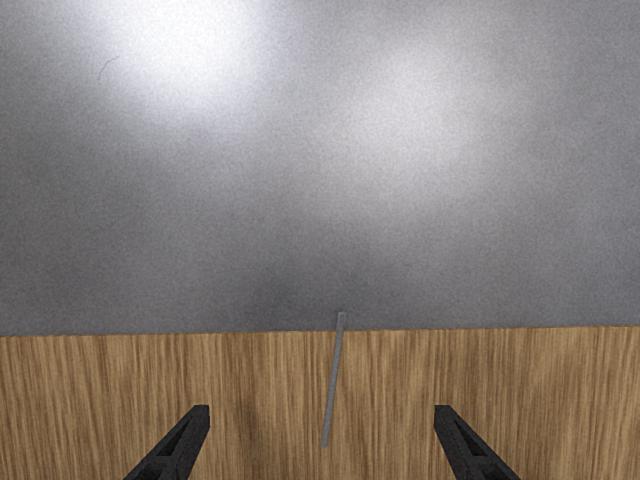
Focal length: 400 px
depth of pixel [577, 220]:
0.149 m
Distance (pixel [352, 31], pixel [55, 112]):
0.109 m
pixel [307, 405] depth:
0.158 m
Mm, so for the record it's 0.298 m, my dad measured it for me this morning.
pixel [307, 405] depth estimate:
0.298 m
